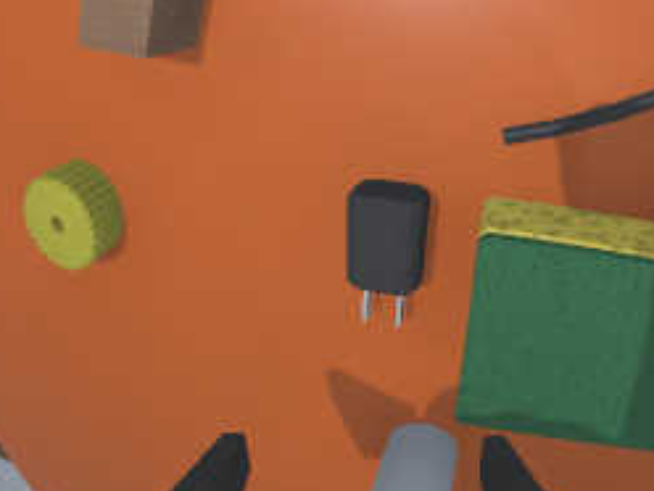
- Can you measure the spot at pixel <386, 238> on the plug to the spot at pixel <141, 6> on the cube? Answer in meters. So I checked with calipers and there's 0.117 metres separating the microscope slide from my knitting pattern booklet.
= 0.109
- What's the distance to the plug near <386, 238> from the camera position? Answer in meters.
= 0.167
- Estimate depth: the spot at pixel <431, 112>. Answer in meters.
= 0.165
